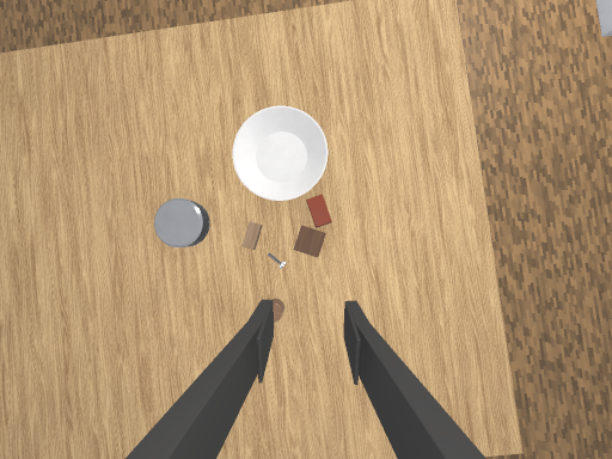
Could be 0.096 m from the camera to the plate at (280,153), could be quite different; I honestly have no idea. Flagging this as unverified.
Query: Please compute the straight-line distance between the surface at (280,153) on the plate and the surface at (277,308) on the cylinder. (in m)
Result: approx 0.274 m
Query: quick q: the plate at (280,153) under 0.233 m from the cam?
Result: No
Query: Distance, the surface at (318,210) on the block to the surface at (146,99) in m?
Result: Around 0.391 m.
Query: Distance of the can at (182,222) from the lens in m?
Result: About 0.38 m from the camera.
